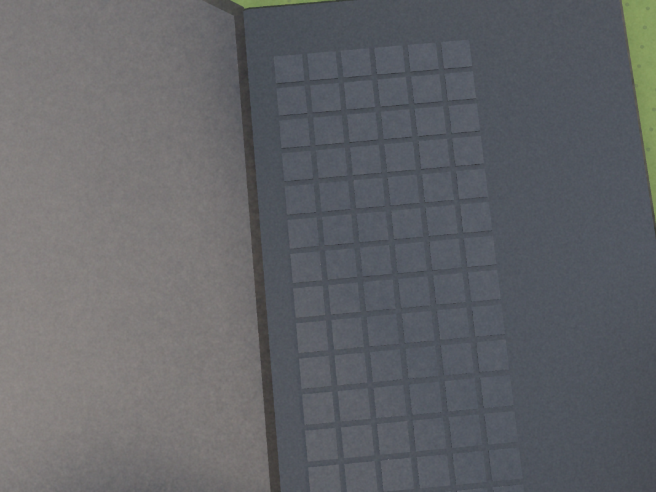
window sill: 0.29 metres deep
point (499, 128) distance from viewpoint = 0.588 metres
